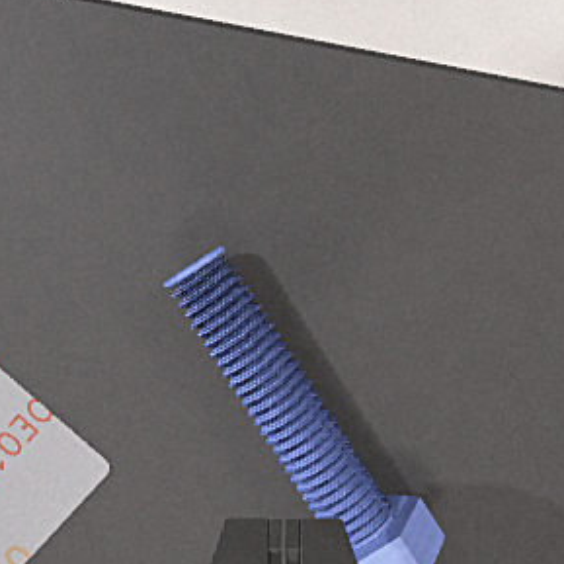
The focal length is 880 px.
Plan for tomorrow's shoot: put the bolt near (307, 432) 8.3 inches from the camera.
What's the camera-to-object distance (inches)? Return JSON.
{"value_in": 9.4}
